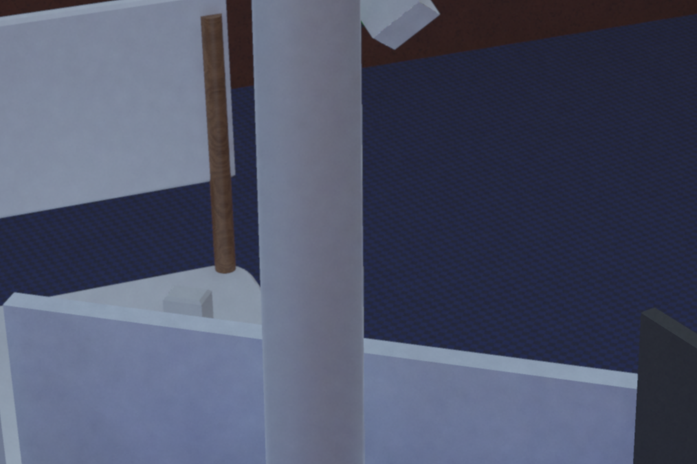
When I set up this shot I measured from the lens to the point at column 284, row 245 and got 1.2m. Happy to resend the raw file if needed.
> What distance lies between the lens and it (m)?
1.2
